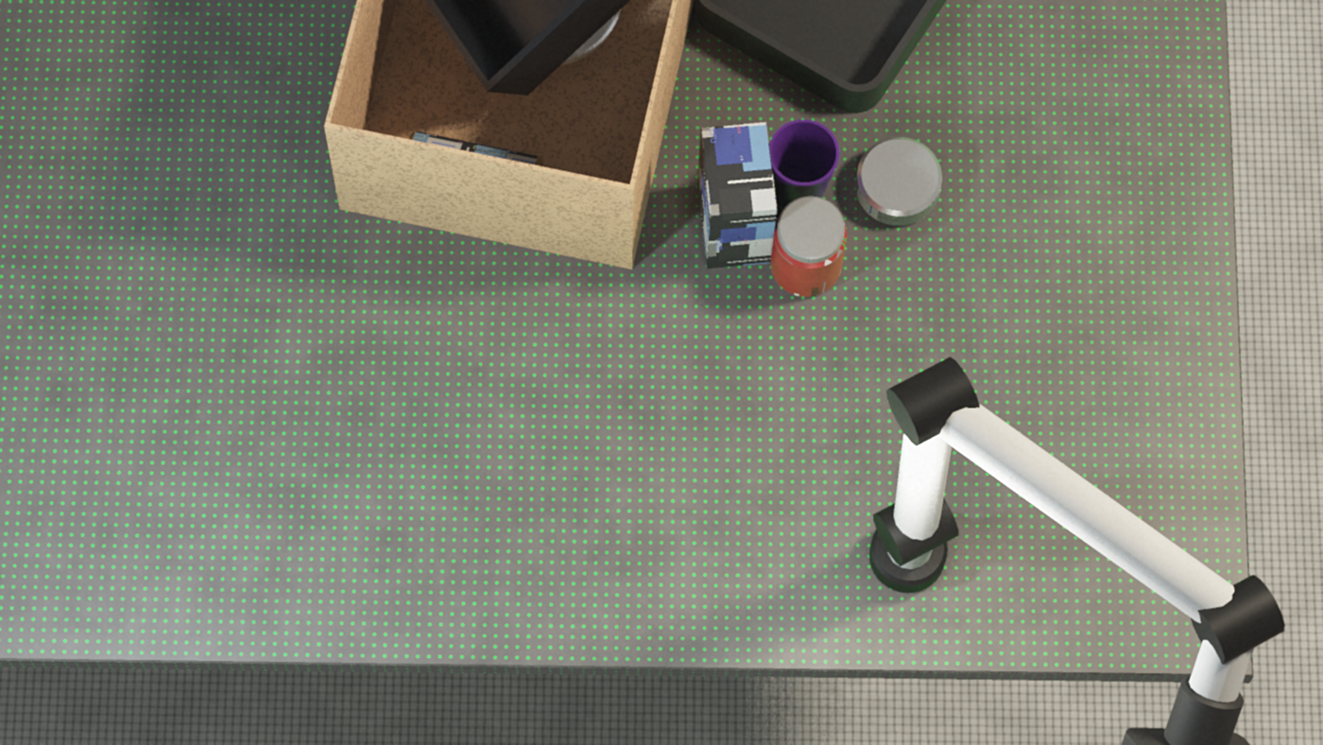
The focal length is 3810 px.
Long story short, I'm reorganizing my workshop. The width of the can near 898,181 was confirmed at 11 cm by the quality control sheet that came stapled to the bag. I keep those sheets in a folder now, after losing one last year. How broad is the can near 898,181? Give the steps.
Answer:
True size = 11.0 cm (from the question)
Answer: 11.0 cm
